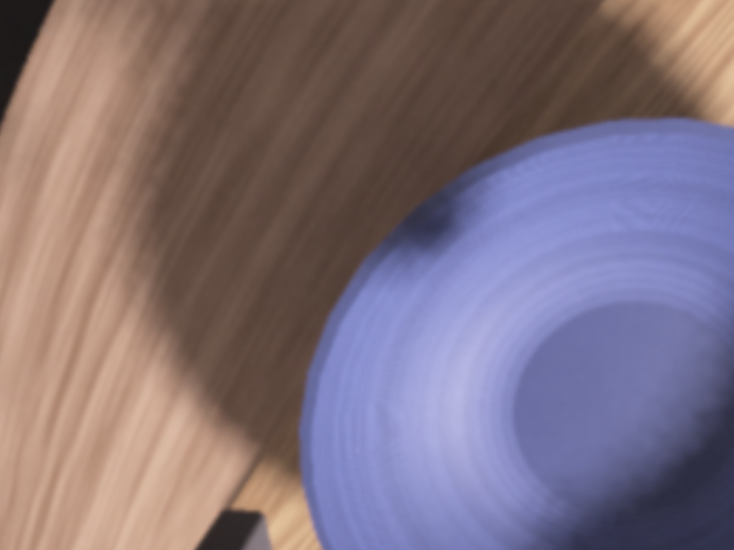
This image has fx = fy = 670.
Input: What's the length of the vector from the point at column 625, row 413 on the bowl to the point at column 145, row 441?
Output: About 165 millimetres
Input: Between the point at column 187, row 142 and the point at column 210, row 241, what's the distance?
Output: About 31 millimetres
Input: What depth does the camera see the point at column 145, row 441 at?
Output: About 229 millimetres
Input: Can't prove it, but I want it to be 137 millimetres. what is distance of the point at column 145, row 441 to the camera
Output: About 229 millimetres
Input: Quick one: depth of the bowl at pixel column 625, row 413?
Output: About 179 millimetres
